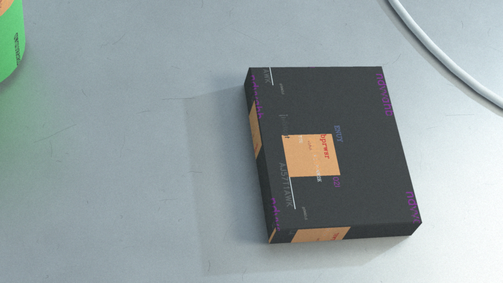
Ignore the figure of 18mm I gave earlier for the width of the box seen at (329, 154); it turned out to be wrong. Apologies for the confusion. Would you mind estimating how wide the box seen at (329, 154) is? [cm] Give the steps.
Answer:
Distance from the camera ≈ 53.1 cm
Endpoints: (256, 163), (400, 140)
Size in the image = √((400 − 256)² + (163 − 140)²) = 146 px
Focal length ≈ 810 px
True size = distance from the camera × size in the image ÷ focal length = 53.1 × 146 ÷ 810 = 9.6 cm
